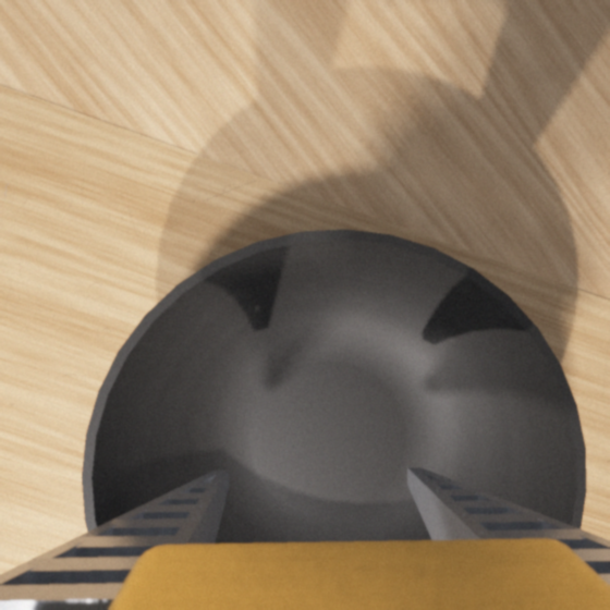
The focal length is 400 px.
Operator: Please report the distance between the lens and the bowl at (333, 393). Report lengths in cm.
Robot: 15.6
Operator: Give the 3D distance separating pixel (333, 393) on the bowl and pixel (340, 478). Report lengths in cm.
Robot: 3.4
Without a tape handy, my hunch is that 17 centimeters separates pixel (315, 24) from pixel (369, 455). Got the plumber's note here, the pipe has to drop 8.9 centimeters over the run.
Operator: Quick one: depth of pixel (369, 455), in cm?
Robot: 15.7
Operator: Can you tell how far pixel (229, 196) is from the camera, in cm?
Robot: 15.6
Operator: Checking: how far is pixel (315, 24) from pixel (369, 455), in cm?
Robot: 16.7
